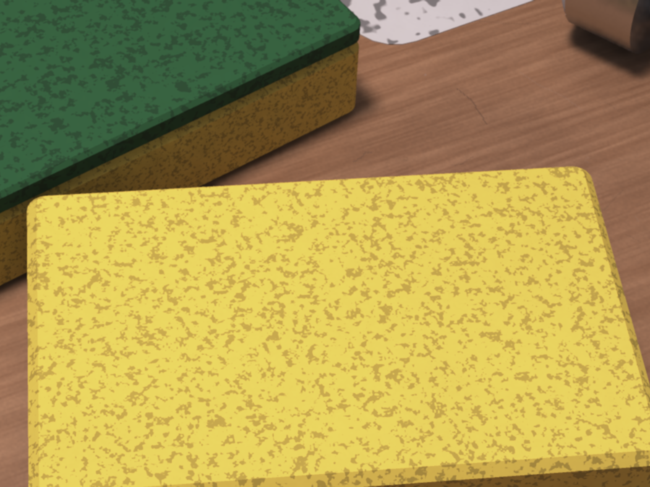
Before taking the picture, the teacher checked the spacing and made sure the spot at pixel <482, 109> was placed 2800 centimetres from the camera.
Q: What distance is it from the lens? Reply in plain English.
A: That 2800 centimetres doesn't fit this picture. I'd estimate 43 centimetres.
